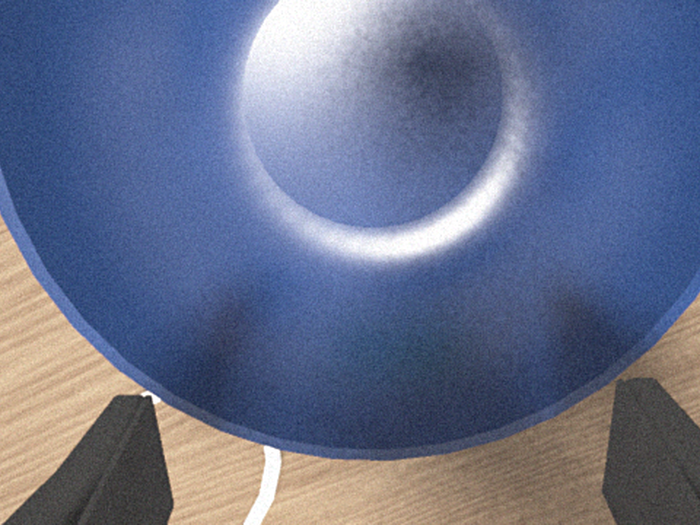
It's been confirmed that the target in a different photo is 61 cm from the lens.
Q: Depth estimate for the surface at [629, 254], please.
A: 14.3 cm or so.
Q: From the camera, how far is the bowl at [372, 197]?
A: Looks like 16.4 cm.
